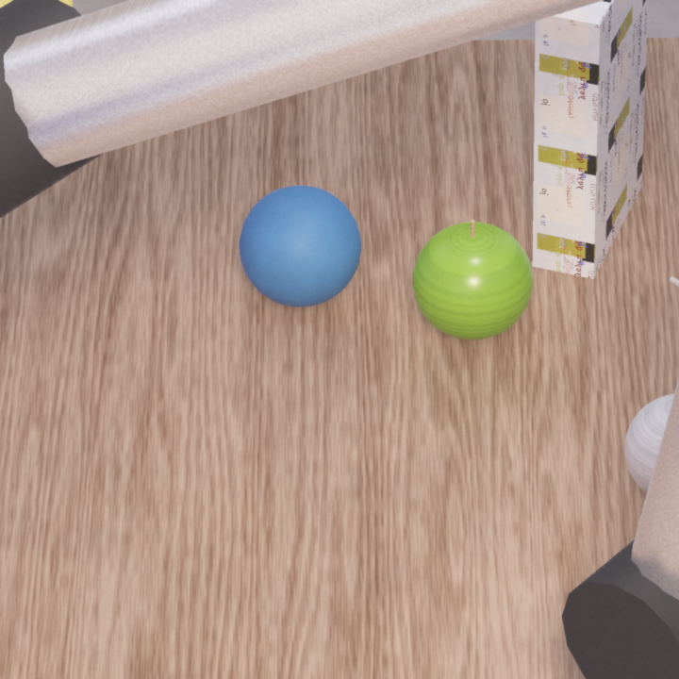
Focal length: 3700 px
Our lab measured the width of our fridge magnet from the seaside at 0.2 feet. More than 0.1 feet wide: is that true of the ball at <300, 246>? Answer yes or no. Yes.
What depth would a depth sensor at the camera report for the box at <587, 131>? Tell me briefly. The distance from the camera to the box at <587, 131> is 6.6 feet.
